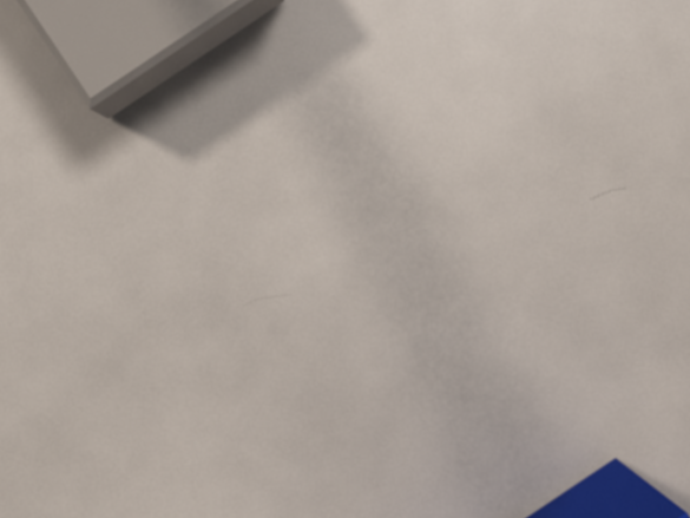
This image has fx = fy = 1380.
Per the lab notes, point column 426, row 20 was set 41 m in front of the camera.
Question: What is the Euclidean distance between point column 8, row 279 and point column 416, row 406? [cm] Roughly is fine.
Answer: about 13 centimetres

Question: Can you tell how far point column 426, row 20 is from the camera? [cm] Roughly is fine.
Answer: I think there's been a mix-up: it looks like 41 centimetres, not 41 m.

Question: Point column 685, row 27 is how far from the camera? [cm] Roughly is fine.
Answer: about 41 centimetres

